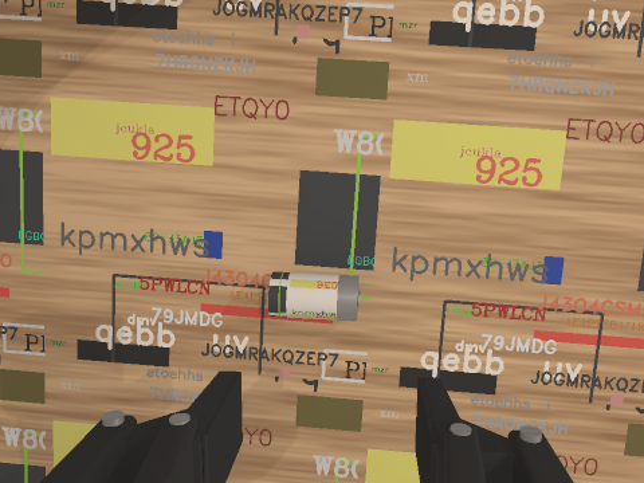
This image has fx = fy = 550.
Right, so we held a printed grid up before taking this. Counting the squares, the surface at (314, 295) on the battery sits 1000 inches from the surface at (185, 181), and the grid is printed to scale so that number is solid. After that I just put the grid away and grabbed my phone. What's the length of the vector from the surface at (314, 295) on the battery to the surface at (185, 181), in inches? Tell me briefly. It looks closer to 4.1 inches, so I'd double-check that 1000 inches.
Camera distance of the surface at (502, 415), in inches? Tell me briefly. About 12.9 inches from the camera.
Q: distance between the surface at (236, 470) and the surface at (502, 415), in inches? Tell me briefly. I get 6.7 inches.
